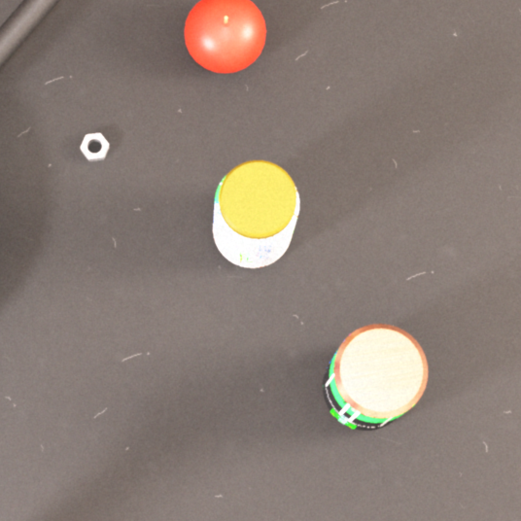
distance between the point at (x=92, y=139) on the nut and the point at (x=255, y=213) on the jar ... 0.19 meters
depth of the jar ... 1.3 meters
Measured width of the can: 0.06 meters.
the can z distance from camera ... 1.2 meters
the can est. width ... 0.06 meters
